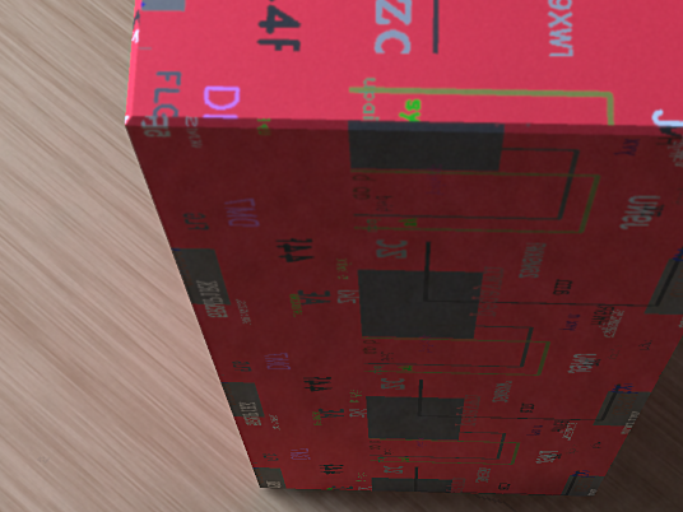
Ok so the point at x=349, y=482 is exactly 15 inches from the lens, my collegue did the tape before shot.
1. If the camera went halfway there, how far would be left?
That comes to 7.5 inches.
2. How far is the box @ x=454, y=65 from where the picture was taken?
The camera is 7.7 inches from the box @ x=454, y=65.
